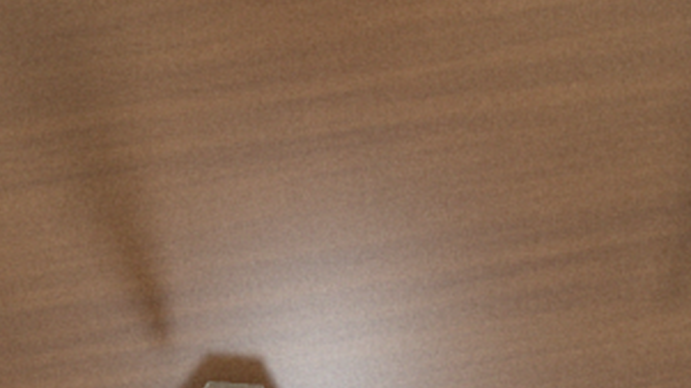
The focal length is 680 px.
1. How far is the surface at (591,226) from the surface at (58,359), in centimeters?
9.3 centimetres
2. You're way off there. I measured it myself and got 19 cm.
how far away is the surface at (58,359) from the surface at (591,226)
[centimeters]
19 centimetres
